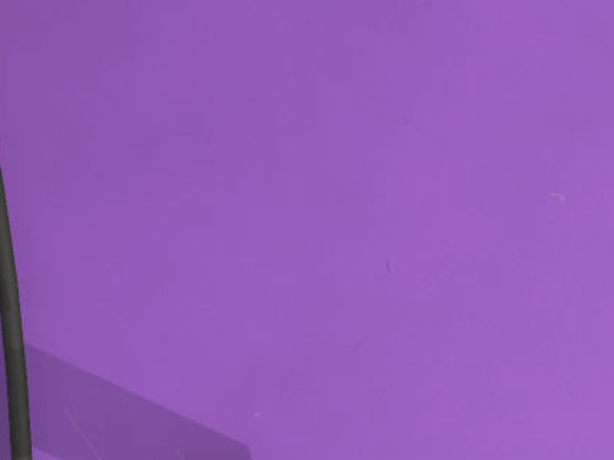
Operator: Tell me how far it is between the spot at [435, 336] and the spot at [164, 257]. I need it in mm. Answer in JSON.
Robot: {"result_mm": 62}
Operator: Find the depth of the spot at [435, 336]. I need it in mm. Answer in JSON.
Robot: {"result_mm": 142}
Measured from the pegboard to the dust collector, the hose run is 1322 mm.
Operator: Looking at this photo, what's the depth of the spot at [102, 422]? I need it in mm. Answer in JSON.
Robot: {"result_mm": 144}
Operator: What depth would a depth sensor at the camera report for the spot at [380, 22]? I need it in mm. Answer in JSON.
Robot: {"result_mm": 150}
